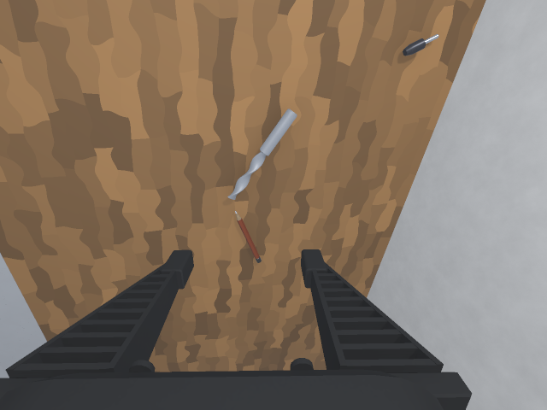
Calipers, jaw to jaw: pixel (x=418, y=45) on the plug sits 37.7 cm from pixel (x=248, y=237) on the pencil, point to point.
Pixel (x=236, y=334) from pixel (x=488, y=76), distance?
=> 92.7 cm
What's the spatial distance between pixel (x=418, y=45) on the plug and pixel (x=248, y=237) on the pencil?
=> According to the information above, 37.7 cm.
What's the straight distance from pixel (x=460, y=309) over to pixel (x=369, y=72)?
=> I get 79.3 cm.
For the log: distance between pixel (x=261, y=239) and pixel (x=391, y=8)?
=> Straight line: 38.6 cm.
